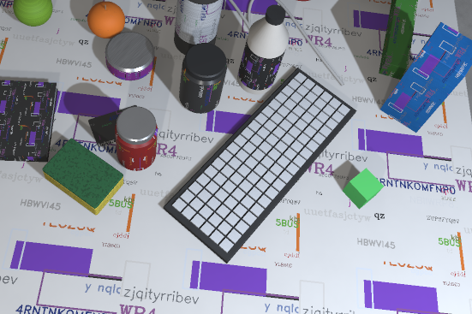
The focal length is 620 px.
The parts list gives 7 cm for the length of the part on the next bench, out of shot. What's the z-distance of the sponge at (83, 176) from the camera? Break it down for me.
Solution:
True size ≈ 10.9 cm
Edges: (55, 155), (112, 196)
Size in the image = √((112 − 55)² + (196 − 155)²) = 70 px
Depth = focal length × true size / size in the image = 620 × 10.9 / 70 = 96.5 cm
